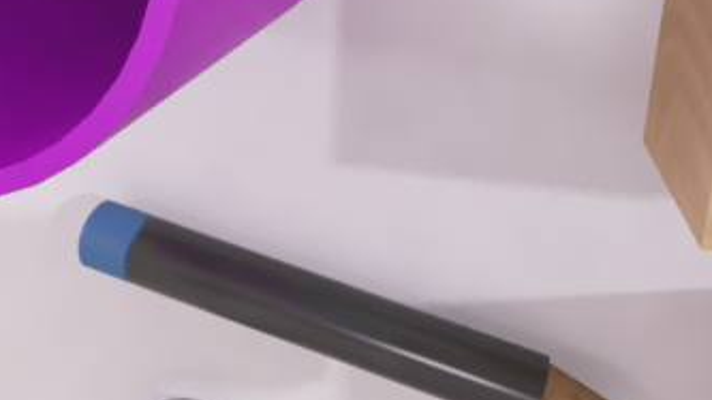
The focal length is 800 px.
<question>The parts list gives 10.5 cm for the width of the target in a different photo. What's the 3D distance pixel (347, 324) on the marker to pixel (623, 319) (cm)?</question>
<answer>6.3 cm</answer>
